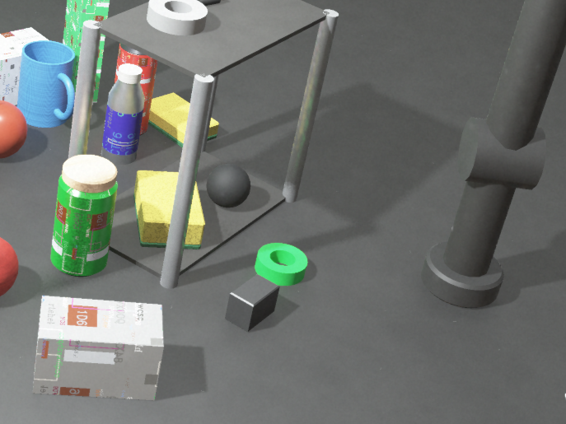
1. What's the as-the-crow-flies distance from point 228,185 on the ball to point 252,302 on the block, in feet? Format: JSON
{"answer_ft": 0.7}
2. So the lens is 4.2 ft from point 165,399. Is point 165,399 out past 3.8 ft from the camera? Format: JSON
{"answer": true}
